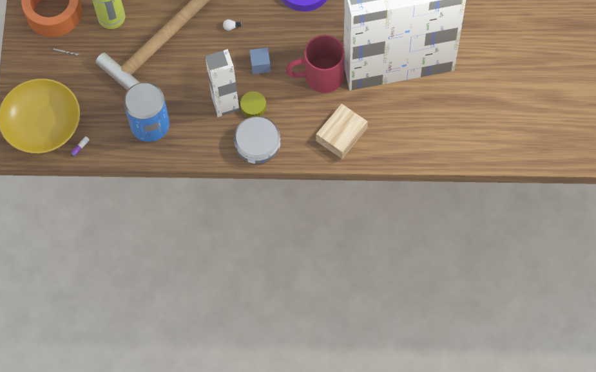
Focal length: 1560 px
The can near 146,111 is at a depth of 281 centimetres.
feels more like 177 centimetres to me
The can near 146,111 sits 281 centimetres from the camera.
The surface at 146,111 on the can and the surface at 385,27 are 46 centimetres apart.
